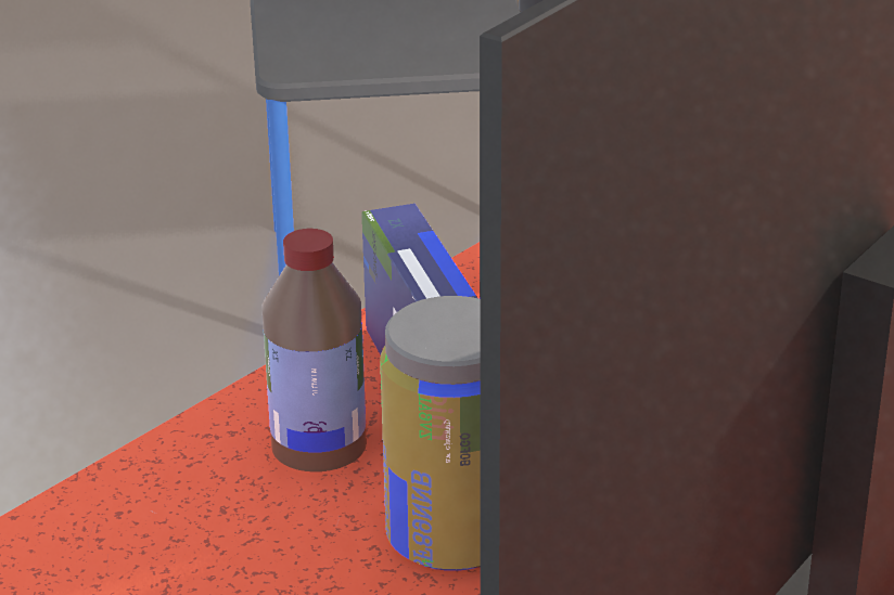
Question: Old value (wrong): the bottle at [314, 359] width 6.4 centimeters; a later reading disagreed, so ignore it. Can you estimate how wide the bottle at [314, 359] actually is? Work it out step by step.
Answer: Distance ≈ 114.7 cm
Edge pixels: (265, 352), (363, 347)
Size in the image = √((363 − 265)² + (352 − 347)²) = 98 px
Focal length ≈ 1870 px
Physical size = distance × size in the image ÷ focal length = 114.7 × 98 ÷ 1870 = 6.0 cm
